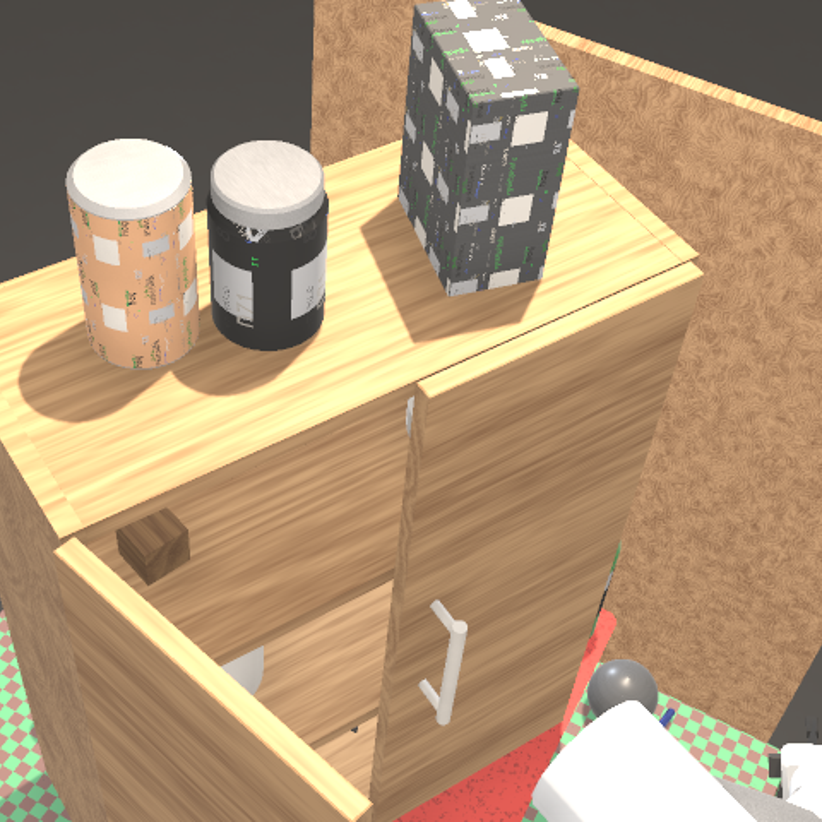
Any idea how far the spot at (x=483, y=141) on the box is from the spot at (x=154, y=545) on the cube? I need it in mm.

347 mm

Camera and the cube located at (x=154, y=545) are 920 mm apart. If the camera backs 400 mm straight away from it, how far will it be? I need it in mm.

1320 mm

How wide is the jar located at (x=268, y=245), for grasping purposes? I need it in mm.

65 mm

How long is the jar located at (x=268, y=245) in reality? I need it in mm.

121 mm

